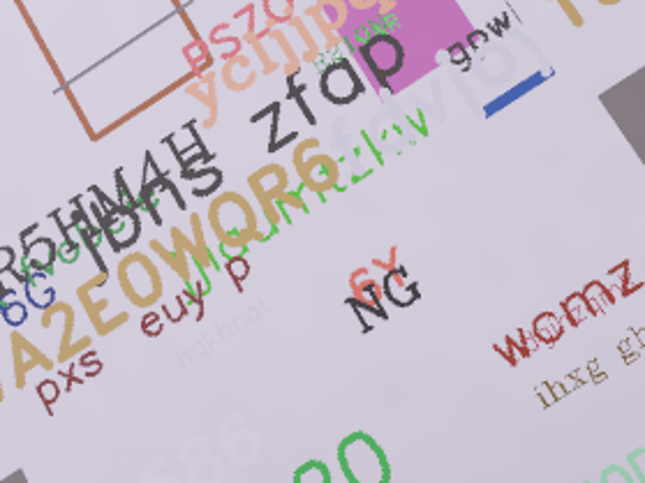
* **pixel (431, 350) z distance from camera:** 7.6 inches
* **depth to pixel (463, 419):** 7.5 inches
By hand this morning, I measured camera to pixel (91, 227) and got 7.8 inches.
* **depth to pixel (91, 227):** 7.8 inches
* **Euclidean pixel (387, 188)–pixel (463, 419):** 1.3 inches
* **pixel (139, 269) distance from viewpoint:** 7.7 inches
